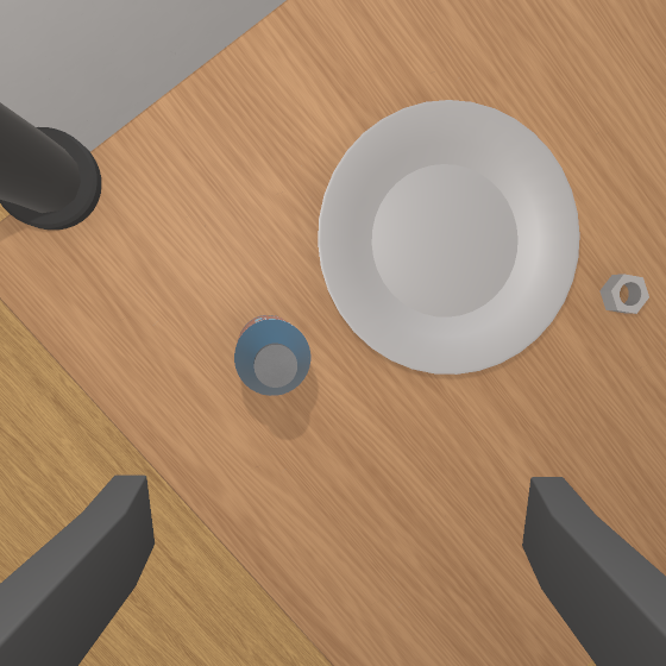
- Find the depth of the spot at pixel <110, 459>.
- 1.432 metres
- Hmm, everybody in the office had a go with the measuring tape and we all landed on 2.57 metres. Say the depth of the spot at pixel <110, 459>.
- 2.57 metres
